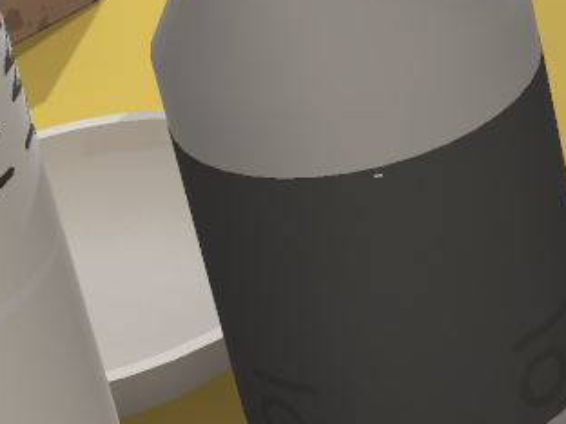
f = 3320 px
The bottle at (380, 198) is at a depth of 43.6 centimetres.
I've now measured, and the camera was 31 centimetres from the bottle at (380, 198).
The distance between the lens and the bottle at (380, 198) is 31 centimetres.
